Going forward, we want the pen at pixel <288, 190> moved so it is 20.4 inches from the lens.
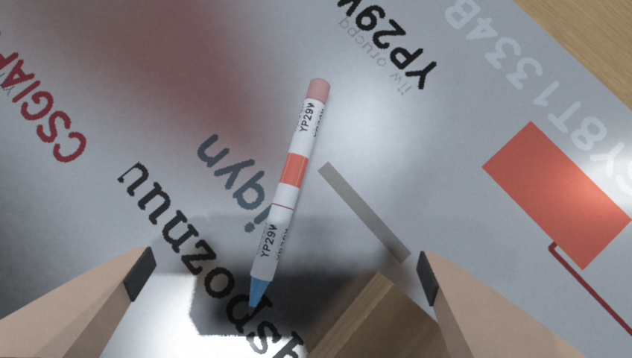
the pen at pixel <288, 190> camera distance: 5.4 inches
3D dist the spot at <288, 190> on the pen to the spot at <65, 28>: 5.7 inches
